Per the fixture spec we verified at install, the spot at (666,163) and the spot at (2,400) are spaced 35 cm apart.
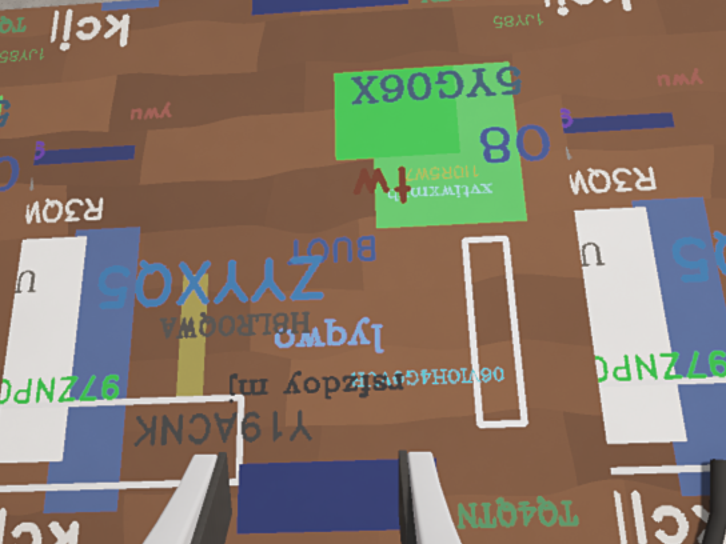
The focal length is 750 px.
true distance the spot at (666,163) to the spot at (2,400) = 35 cm
